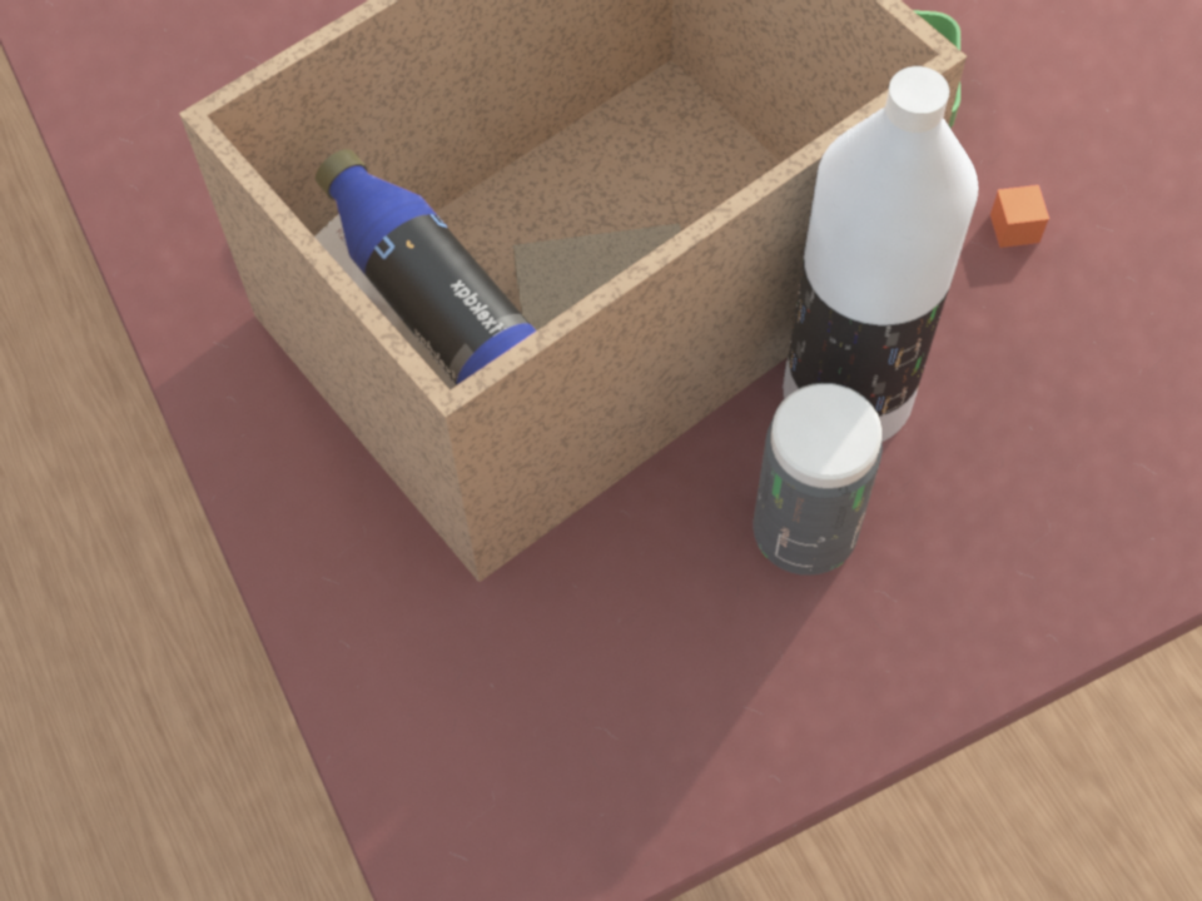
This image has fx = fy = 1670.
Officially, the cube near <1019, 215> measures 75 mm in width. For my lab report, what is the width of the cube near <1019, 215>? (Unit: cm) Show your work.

True size = 7.5 cm (your figure)
Answer: 7.5 cm
